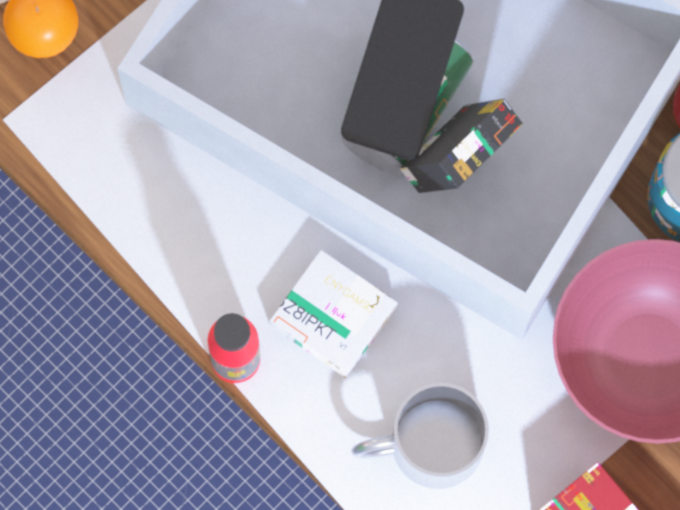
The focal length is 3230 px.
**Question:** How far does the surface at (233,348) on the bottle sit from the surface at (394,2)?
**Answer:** Approx. 1.1 feet

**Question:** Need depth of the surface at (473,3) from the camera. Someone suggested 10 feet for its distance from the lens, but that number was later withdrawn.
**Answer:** Approx. 9.3 feet

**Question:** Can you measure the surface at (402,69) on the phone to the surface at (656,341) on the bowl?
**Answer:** Approx. 1 foot

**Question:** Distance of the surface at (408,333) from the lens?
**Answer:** Approx. 9.1 feet

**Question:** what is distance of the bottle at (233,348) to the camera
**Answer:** Approx. 8.6 feet

